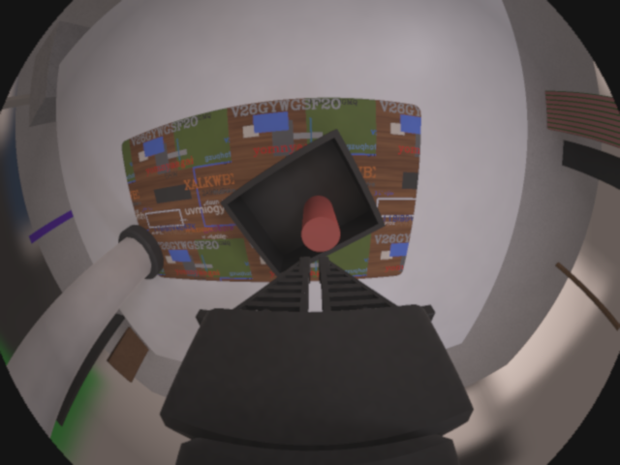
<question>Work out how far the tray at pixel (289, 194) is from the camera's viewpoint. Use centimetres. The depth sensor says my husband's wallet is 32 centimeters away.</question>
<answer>It's 21.5 centimeters away.</answer>
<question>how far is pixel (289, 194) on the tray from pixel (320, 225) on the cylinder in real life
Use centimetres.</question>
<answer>roughly 7 centimeters</answer>
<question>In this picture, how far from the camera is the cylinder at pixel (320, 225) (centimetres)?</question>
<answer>Around 16.3 centimeters.</answer>
